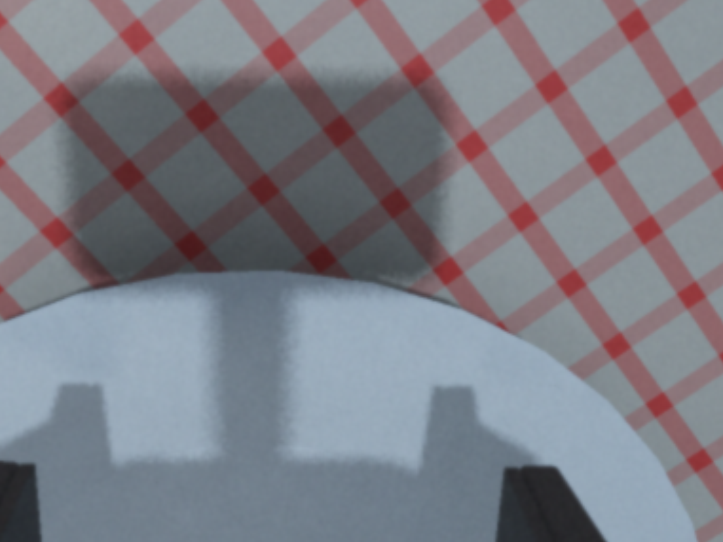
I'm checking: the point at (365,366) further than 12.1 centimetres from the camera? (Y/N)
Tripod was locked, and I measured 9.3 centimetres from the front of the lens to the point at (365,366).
N
